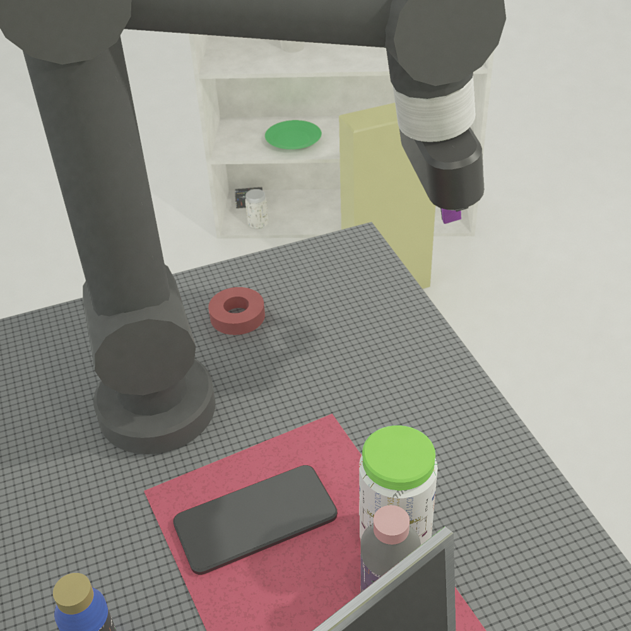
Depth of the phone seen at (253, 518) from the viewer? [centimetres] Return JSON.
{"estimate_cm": 86.3}
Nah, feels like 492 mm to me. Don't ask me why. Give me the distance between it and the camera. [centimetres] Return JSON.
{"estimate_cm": 86.3}
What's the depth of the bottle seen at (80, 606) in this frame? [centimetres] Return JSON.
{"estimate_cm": 70.3}
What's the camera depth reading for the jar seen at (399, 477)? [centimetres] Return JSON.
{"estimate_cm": 74.4}
